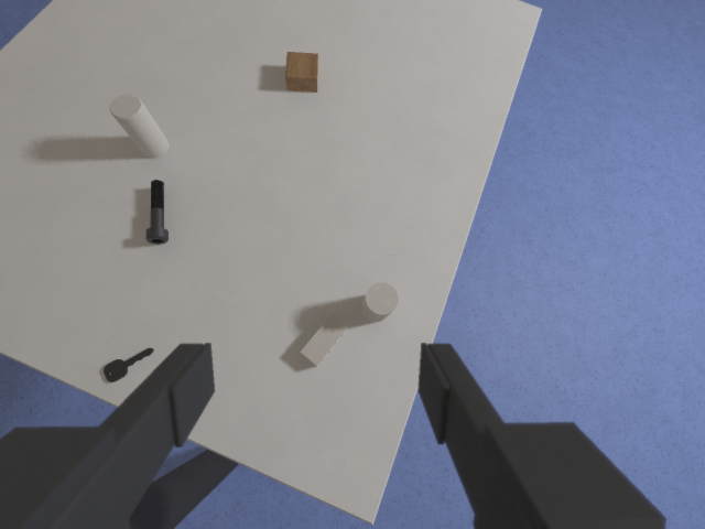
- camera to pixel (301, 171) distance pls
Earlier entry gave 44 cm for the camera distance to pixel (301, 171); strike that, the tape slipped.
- It's 49.7 cm away.
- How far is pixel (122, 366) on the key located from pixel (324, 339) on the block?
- Just about 23.1 cm.
